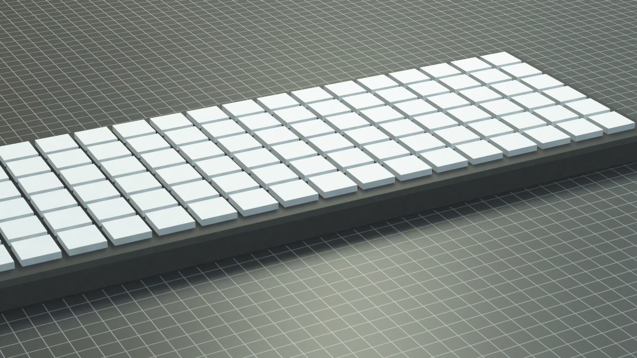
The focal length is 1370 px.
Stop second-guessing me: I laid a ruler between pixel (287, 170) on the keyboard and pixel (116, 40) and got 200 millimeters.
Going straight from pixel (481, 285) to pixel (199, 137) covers 134 millimeters.
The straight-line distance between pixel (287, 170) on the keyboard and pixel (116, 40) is 200 millimeters.
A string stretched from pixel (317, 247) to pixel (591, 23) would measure 274 millimeters.
